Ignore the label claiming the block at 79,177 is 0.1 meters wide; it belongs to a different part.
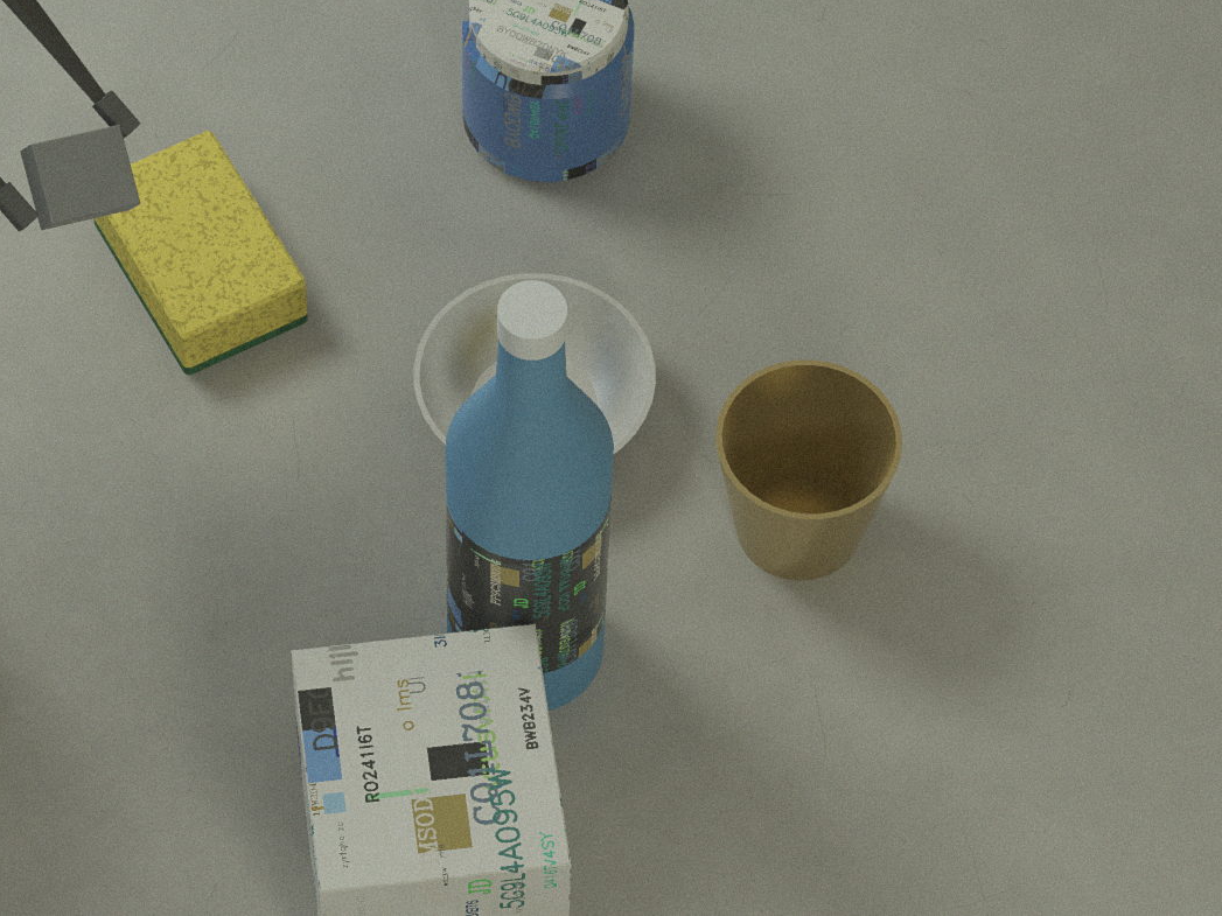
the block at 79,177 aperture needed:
0.05 meters
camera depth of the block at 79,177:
2.03 meters
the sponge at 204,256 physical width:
0.08 meters
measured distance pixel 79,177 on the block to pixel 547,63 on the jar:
0.32 meters
